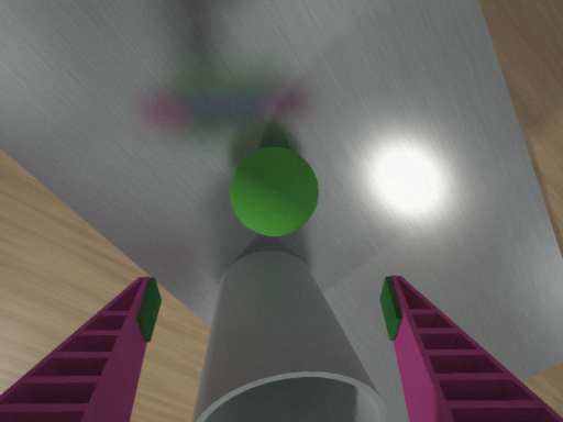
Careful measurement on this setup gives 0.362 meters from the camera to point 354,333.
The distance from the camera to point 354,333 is 0.362 meters.
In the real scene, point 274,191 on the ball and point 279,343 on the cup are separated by 0.081 meters, point to point.
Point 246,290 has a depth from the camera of 0.259 meters.
